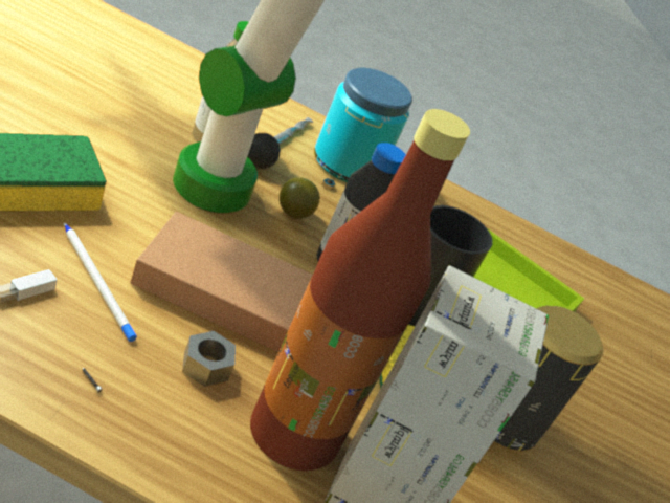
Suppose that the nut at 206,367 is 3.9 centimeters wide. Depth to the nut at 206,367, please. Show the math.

True size = 3.9 cm (given)
Edge pixels: (185, 351), (232, 366)
Size in pixels = √((232 - 185)² + (366 - 351)²) = 49 px
Focal length ≈ 910 px
Distance from the camera = focal length × true size / size in pixels = 910 × 3.9 / 49 = 72.4 cm
